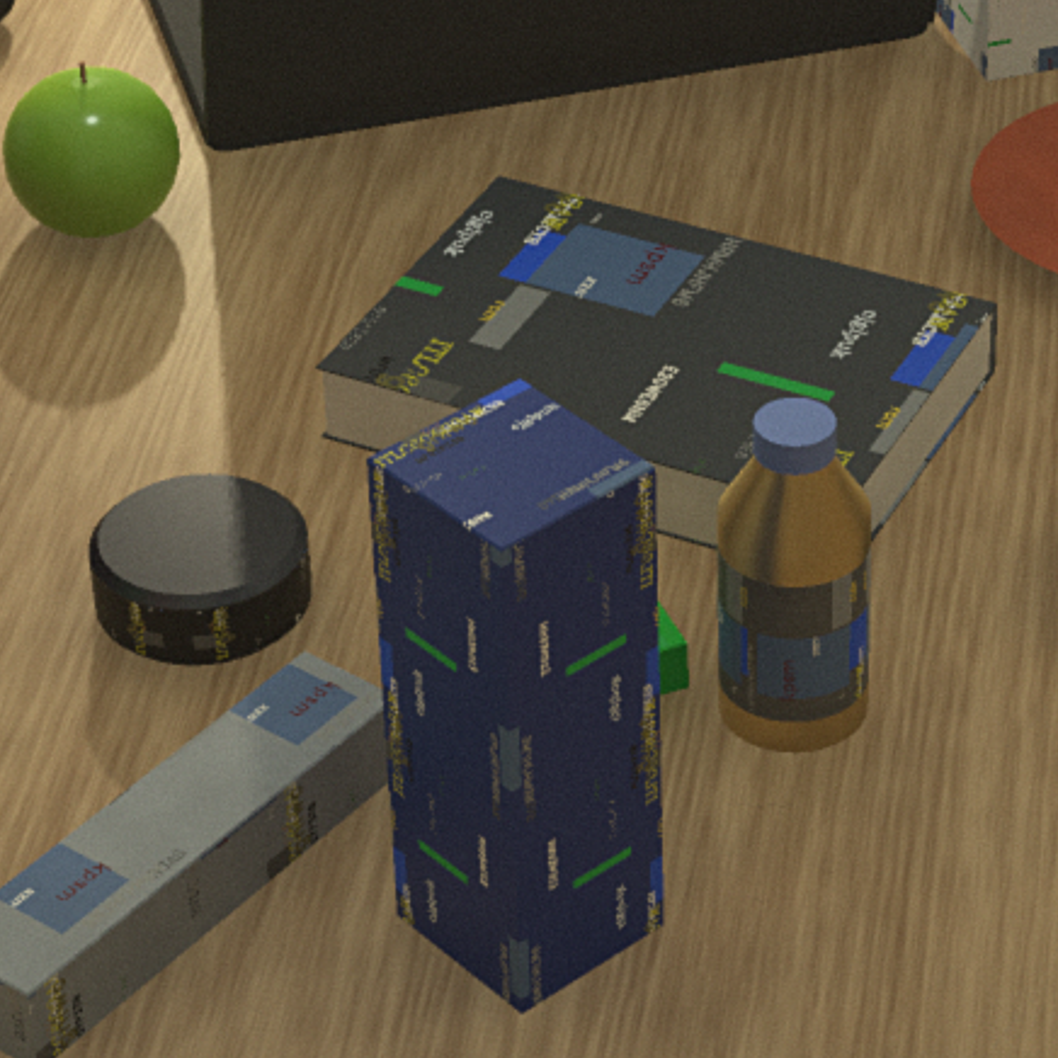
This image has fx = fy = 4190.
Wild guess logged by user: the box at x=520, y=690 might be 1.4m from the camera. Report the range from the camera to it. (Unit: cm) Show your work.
Actual span: about 22.0 cm
Endpoints: (505, 387), (545, 998)
Span in the image = sqrt((545 - 505)^2 + (998 - 387)^2) = 612 px
Depth = focal length * actual span / span in the image = 4190 * 22.0 / 612 = 150.6 cm
